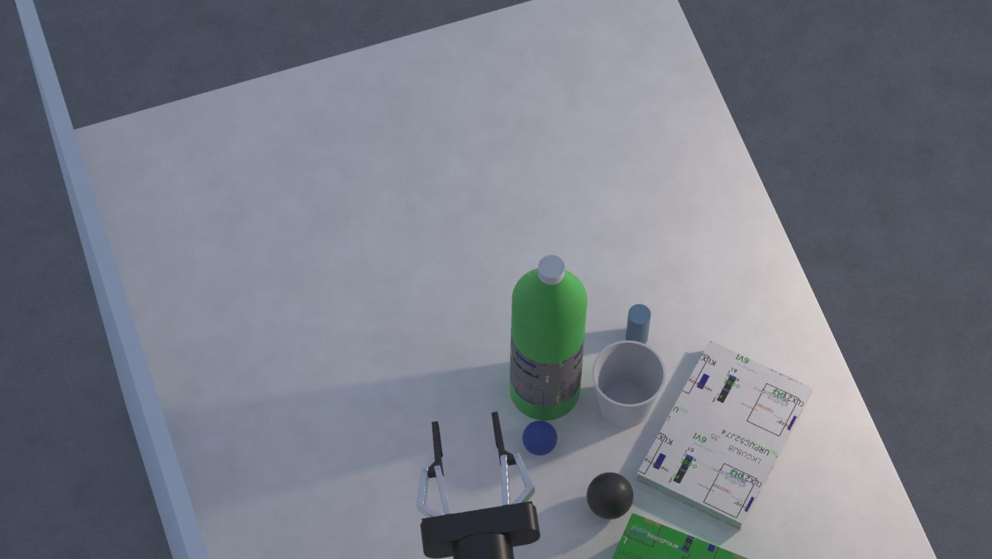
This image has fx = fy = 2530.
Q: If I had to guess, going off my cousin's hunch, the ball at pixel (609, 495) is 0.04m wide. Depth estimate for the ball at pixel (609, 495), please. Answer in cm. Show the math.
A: Physical size ≈ 5.5 cm
Edges: (587, 495), (633, 495)
Apparent size = 633 - 587 = 46 px
Distance = focal length * physical size / apparent size = 2530 * 5.5 / 46 = 302.5 cm
